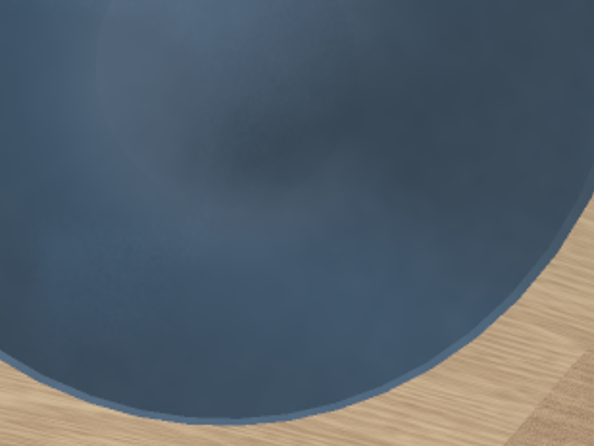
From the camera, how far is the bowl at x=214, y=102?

~17.1cm.

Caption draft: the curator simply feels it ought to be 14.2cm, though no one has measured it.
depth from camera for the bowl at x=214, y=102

~17.1cm.

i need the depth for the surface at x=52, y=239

~16.6cm.

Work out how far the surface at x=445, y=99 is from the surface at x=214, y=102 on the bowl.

~6.3cm.

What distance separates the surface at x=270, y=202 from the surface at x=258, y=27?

~5cm.

